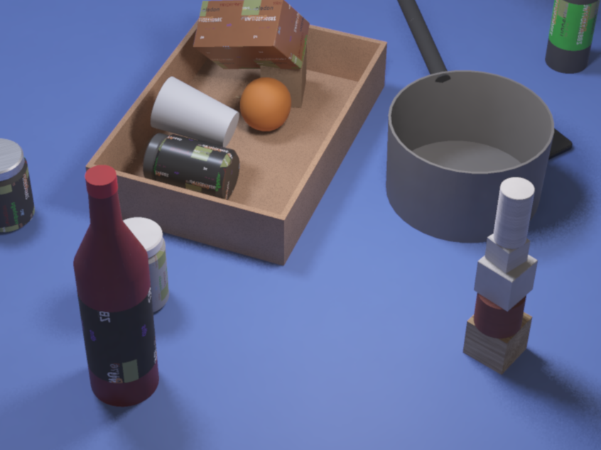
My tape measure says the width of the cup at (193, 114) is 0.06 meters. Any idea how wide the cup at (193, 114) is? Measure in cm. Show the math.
Real span = 6.0 cm, as given
There's nothing to calculate: the width is 6.0 cm.
